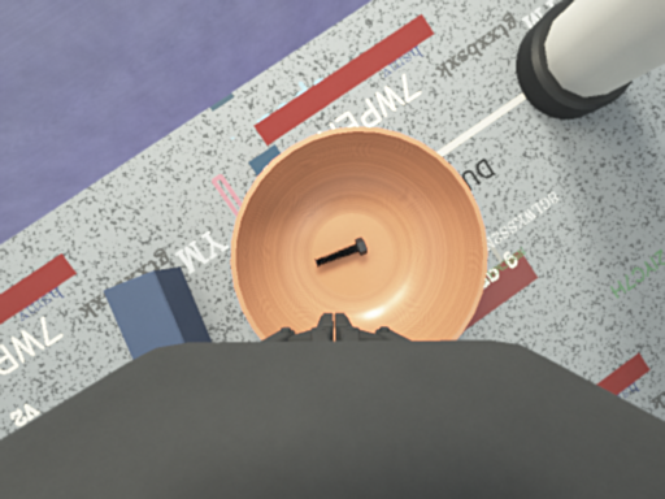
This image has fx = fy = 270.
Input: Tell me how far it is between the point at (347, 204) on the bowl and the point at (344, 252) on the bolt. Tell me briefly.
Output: approx 0.04 m
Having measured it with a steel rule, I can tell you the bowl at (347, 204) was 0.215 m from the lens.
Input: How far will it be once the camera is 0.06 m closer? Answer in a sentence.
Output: That comes to 0.155 m.
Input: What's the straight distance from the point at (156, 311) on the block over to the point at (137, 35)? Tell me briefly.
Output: 0.561 m
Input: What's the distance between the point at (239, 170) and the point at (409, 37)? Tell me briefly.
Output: Straight line: 0.179 m.
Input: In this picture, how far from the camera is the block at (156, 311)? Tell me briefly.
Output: 0.178 m.
